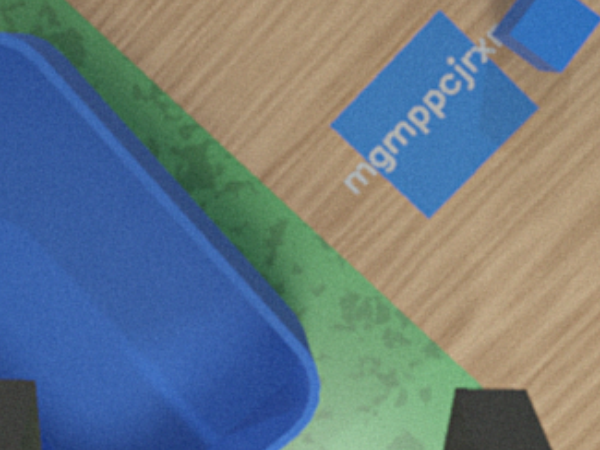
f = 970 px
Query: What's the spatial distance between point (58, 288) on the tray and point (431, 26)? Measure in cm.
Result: I get 16.6 centimeters.
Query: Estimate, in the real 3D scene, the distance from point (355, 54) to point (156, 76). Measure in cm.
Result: Just about 7.2 centimeters.
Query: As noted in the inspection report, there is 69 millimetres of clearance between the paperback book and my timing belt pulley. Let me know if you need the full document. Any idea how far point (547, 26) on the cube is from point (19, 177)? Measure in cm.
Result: The distance is about 19.1 centimeters.
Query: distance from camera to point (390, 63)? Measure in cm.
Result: Maybe 35.3 centimeters.
